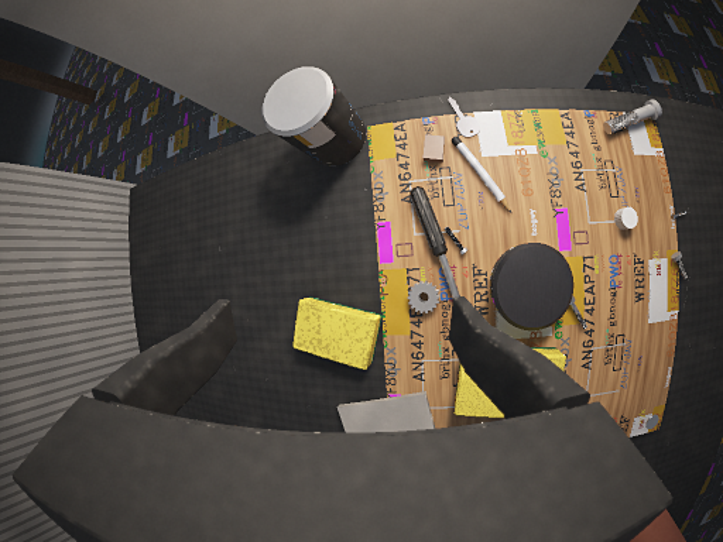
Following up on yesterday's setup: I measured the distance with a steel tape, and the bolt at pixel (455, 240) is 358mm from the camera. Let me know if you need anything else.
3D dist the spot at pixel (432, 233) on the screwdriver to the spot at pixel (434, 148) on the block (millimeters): 107
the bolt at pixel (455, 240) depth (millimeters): 358
